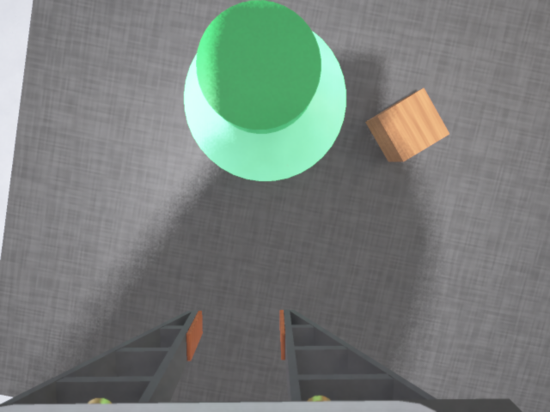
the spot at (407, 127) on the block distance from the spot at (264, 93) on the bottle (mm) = 154
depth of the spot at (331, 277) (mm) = 264
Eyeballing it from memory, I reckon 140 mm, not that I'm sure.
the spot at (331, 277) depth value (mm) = 264
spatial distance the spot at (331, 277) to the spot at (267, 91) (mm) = 193
